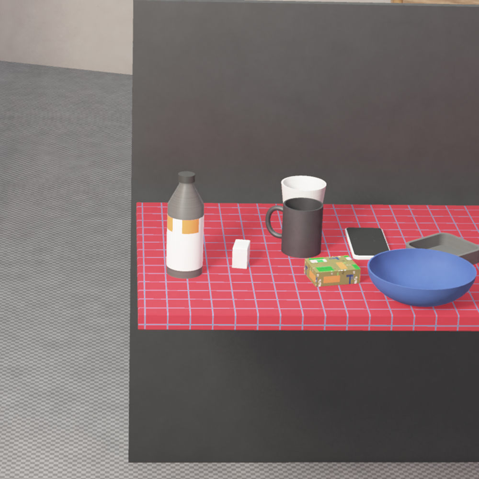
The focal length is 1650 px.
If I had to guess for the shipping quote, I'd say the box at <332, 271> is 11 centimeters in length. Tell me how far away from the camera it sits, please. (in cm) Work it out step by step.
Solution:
Actual size ≈ 10.3 cm
Endpoints: (304, 273), (360, 268)
Size in the image = √((360 − 304)² + (273 − 268)²) = 56 px
Depth = focal length × actual size / size in the image = 1650 × 10.3 / 56 = 303.5 cm
